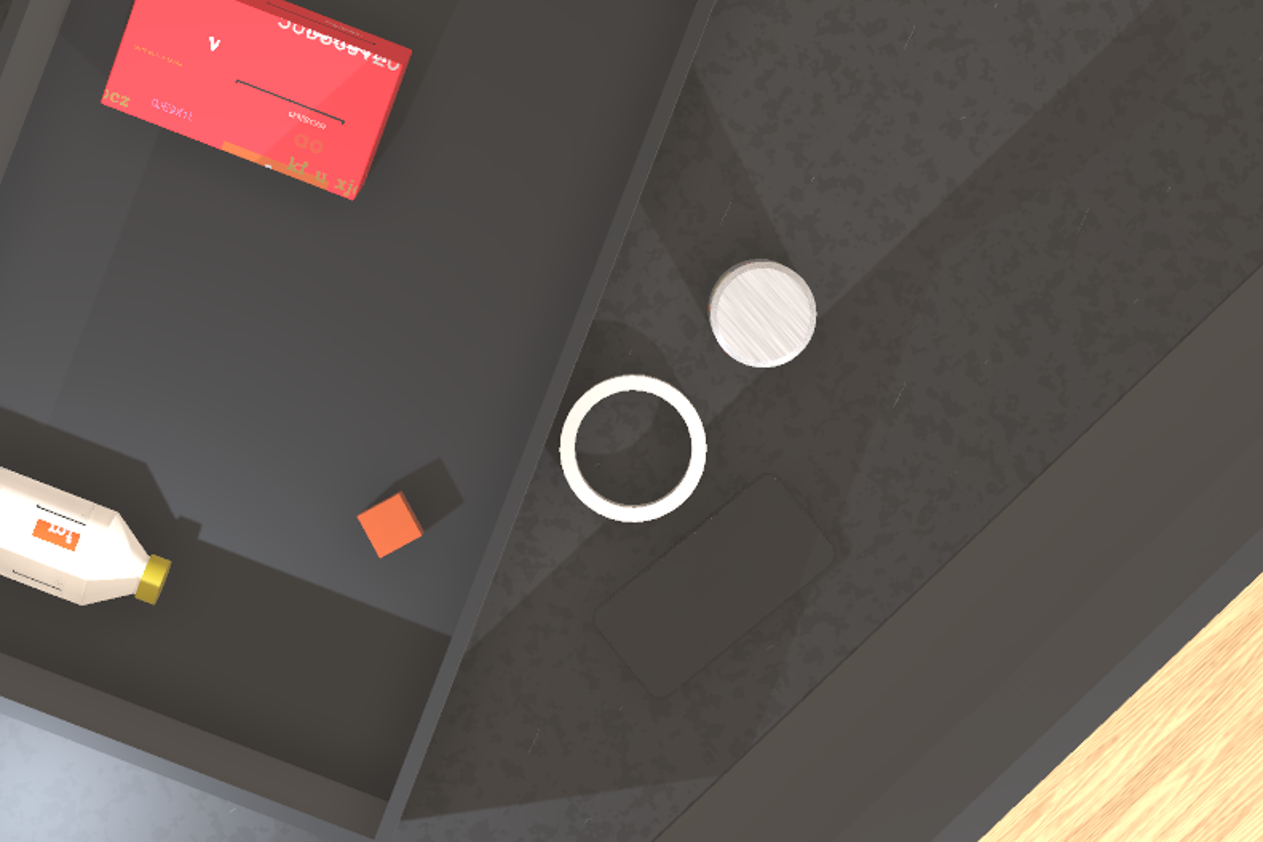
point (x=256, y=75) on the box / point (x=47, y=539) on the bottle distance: 0.32 metres
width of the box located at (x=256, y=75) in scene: 0.1 metres
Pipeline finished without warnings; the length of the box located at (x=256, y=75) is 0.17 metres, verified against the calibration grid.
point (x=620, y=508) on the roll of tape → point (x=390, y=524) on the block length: 0.14 metres
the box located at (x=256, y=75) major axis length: 0.17 metres
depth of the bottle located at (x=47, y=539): 2.73 metres
